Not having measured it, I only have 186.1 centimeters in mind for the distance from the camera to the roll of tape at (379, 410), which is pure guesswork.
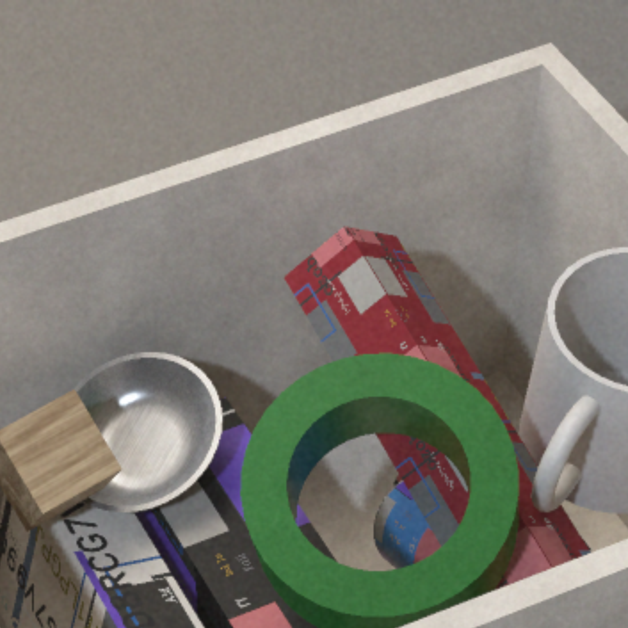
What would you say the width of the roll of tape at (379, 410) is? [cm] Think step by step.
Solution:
Depth ≈ 95.9 cm
Opposite edges: (253, 538), (510, 438)
Size in pixels = √((510 − 253)² + (538 − 438)²) = 276 px
Focal length ≈ 2320 px
Physical size = depth × size in pixels ÷ focal length = 95.9 × 276 ÷ 2320 = 11.4 cm
